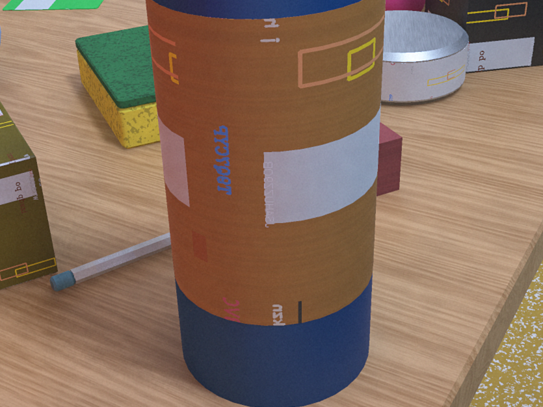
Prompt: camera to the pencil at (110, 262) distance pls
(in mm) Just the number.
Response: 382

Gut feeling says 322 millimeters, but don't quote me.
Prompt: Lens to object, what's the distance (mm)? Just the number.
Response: 382

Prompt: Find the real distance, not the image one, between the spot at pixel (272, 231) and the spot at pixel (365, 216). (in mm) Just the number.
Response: 37

